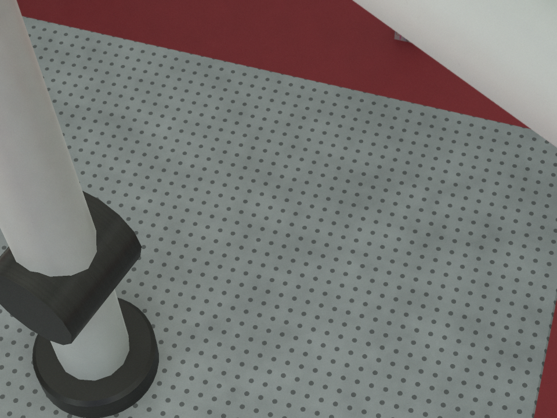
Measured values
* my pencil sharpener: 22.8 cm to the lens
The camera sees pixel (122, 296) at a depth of 112.3 cm.
